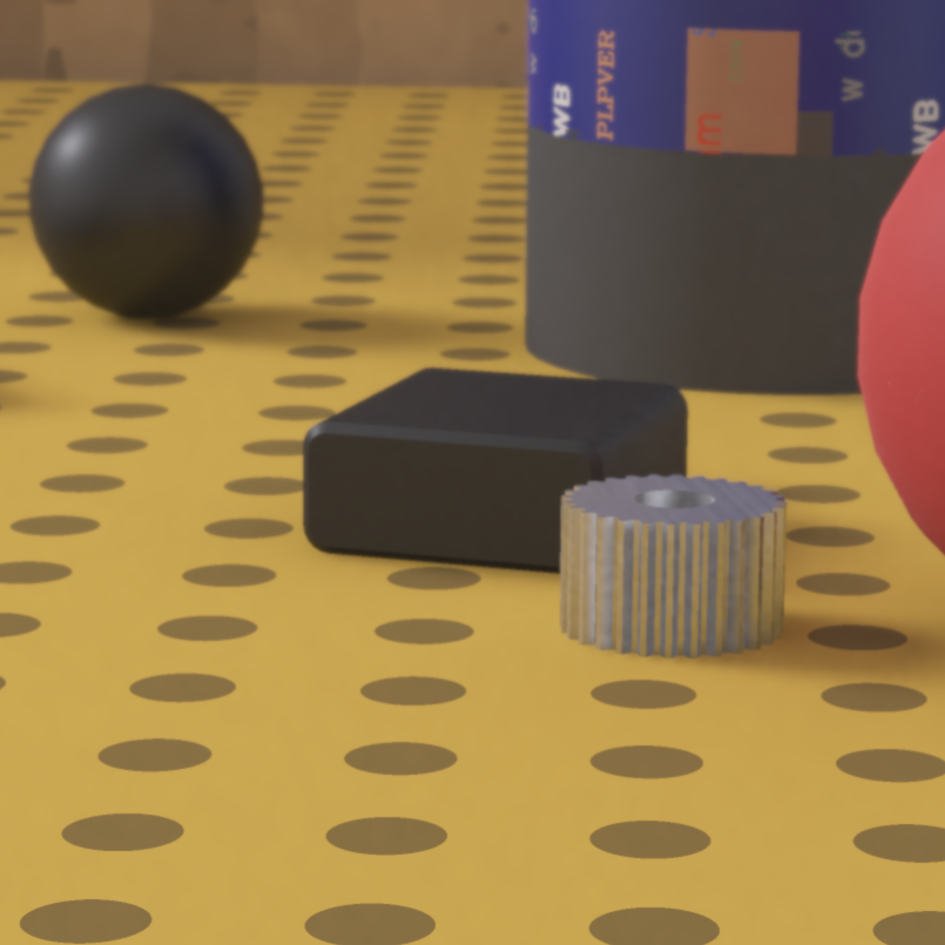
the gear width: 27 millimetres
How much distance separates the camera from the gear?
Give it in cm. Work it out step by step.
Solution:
Actual size: about 2.7 cm (from the question)
Opposite edges: (561, 564), (784, 568)
Size in pixels = sqrt((784 - 561)^2 + (568 - 564)^2) = 223 px
Focal length: about 3560 px
Depth = focal length * actual size / size in pixels = 3560 * 2.7 / 223 = 43.1 cm
